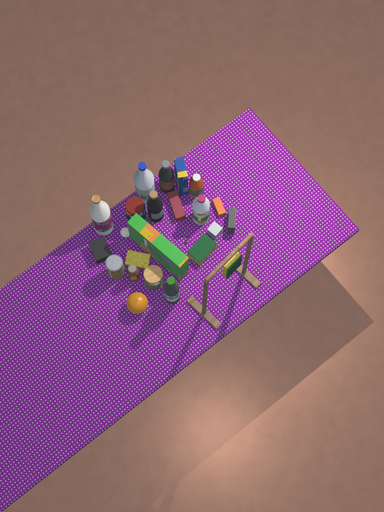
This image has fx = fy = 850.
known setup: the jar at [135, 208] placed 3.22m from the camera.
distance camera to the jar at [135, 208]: 3.22m
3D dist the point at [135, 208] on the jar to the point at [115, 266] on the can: 0.24m
